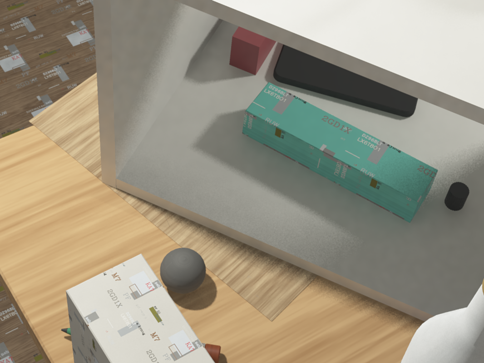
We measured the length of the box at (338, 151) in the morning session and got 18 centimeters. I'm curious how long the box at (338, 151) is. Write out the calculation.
Real size ≈ 18.0 cm (given)
Answer: 18.0 cm
